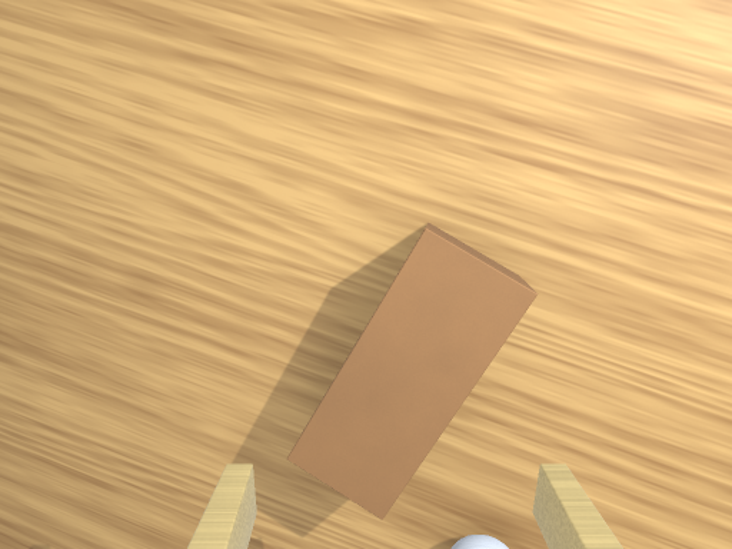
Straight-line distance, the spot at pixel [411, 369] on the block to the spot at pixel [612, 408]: 0.108 m.
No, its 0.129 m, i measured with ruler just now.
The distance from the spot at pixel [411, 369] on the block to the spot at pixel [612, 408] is 0.129 m.
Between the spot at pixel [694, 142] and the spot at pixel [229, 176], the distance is 0.253 m.
